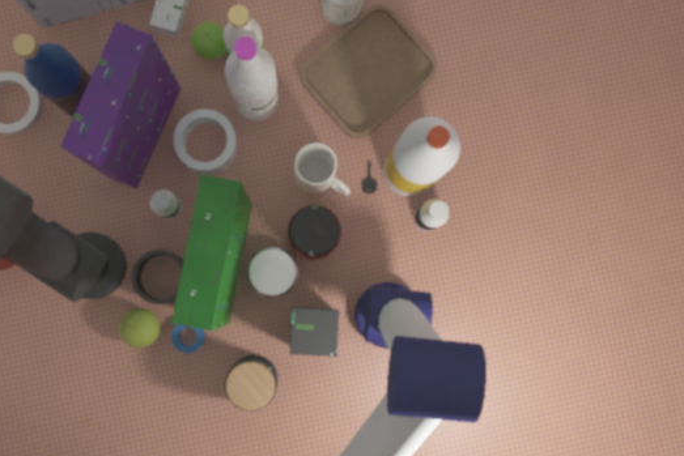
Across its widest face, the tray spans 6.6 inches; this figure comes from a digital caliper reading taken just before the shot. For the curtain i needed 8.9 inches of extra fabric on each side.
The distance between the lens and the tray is 46.8 inches.
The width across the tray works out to 6.6 inches.
